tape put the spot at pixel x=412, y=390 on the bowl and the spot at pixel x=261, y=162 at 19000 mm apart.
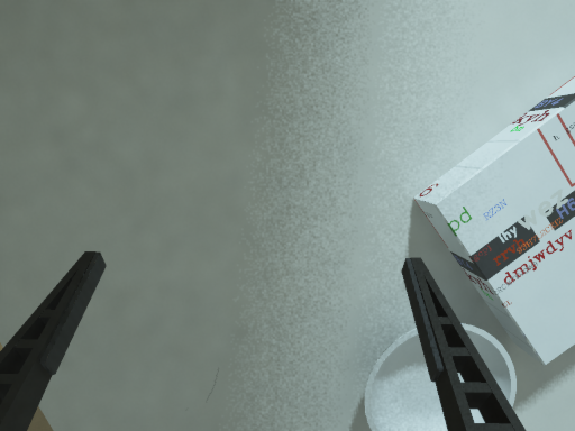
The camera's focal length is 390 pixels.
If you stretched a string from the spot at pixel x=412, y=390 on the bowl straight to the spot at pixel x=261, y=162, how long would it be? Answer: It looks closer to 152 mm, so I'd double-check that 19000 mm.
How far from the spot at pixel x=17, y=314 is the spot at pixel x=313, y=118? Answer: ~180 mm
